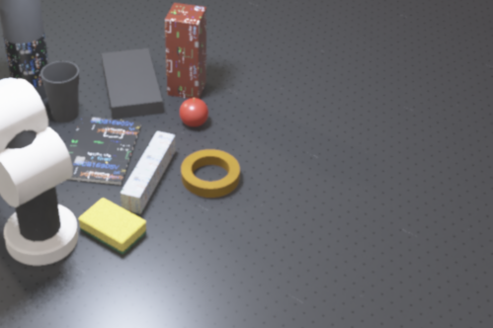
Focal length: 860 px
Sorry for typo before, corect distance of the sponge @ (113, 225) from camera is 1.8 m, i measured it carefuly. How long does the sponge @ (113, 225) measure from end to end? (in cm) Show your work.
Depth = 180.0 cm (given)
Opposite edges: (86, 210), (137, 239)
Apparent span = sqrt((137 - 86)^2 + (239 - 210)^2) = 59 px
Actual span = depth * apparent span / focal length = 180.0 * 59 / 860 = 12.3 cm
